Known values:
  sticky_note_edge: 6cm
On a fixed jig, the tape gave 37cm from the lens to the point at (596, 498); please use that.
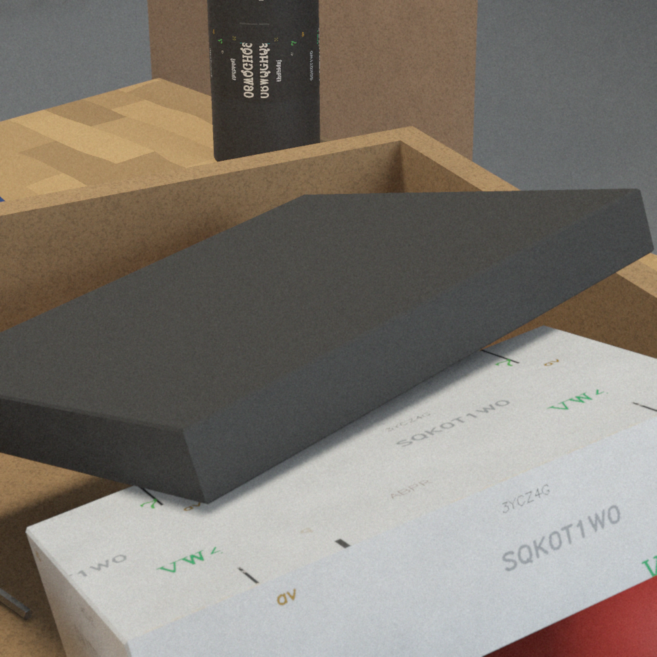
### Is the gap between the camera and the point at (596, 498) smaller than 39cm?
Yes.

